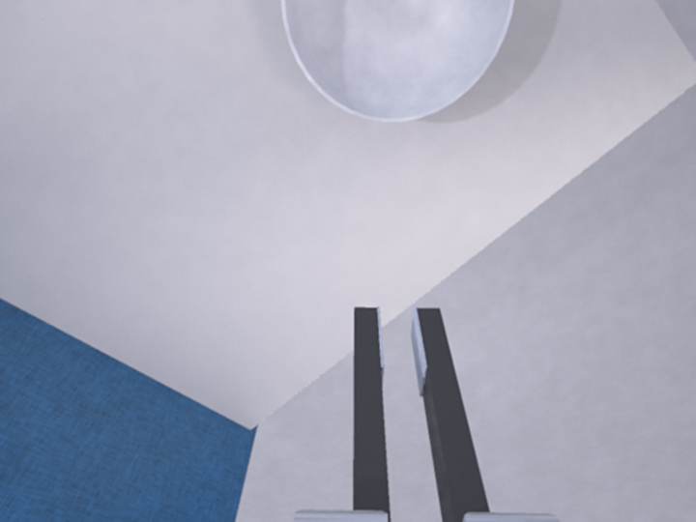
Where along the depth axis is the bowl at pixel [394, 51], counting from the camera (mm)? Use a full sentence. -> The camera is separated from the bowl at pixel [394, 51] by 405 mm.
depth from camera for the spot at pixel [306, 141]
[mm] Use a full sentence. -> The distance between the lens and the spot at pixel [306, 141] is 461 mm.
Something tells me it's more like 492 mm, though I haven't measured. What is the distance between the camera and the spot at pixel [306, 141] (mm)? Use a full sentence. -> The depth of the spot at pixel [306, 141] is 461 mm.
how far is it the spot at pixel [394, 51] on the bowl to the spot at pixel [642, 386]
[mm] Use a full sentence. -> The vector from the spot at pixel [394, 51] on the bowl to the spot at pixel [642, 386] has a length of 1925 mm.
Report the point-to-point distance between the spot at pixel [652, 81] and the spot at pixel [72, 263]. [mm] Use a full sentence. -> As the crow flies, the spot at pixel [652, 81] to the spot at pixel [72, 263] is 681 mm.
